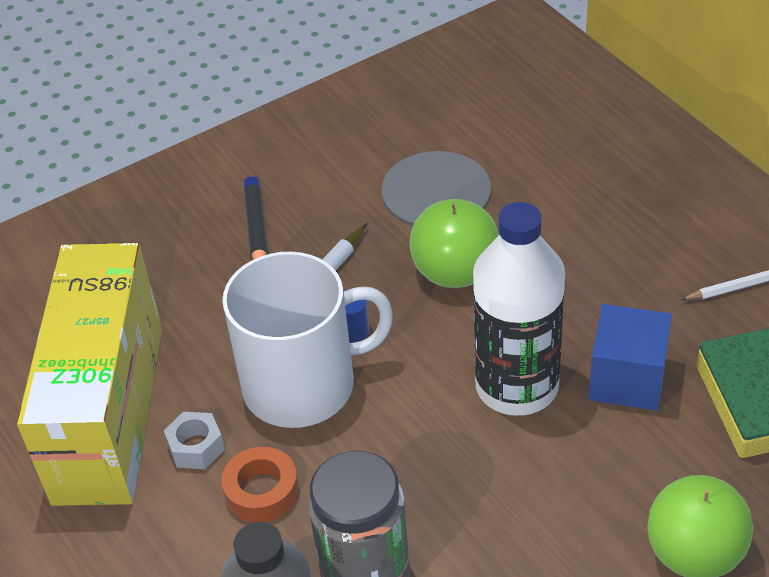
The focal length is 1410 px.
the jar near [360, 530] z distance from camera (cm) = 91
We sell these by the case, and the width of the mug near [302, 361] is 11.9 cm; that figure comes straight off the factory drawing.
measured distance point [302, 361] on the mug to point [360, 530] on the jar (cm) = 17.5
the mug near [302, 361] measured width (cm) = 11.9
